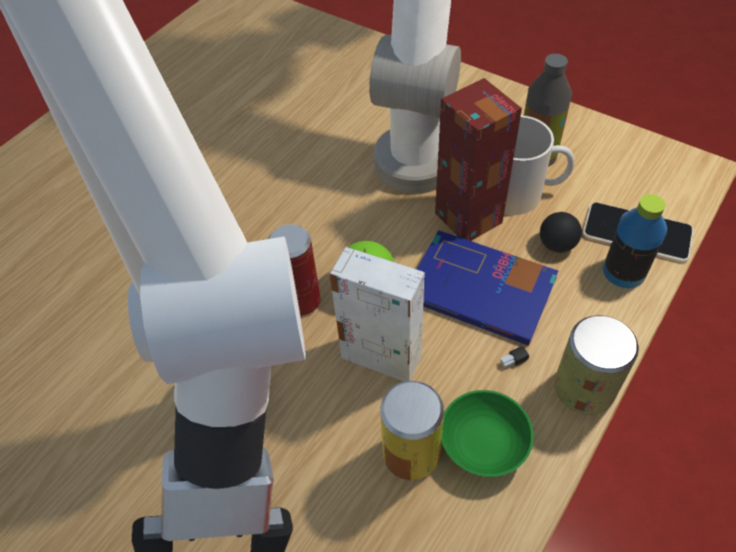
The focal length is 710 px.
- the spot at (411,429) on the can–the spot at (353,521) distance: 14.8 cm
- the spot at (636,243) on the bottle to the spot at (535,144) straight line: 22.6 cm
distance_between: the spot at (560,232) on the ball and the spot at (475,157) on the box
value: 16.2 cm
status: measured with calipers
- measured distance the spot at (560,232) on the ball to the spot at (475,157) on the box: 16.2 cm
